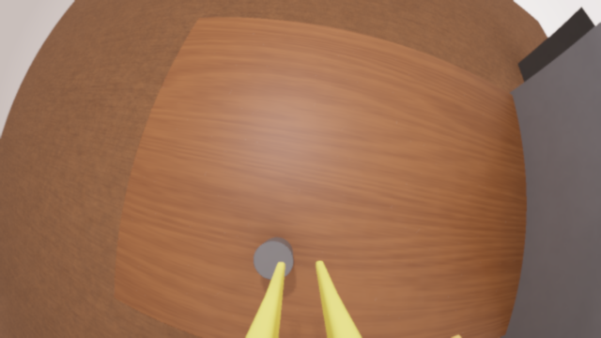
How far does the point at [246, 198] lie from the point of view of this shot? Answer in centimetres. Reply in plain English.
About 33.7cm from the camera.
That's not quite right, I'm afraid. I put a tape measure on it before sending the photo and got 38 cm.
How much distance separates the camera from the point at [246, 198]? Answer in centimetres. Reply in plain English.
That's 38cm.
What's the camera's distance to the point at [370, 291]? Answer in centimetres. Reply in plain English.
Depth: 35cm.
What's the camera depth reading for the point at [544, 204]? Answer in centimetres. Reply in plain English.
Depth: 33.4cm.
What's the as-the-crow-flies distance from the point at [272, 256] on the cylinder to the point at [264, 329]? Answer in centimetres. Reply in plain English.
I get 21.4cm.
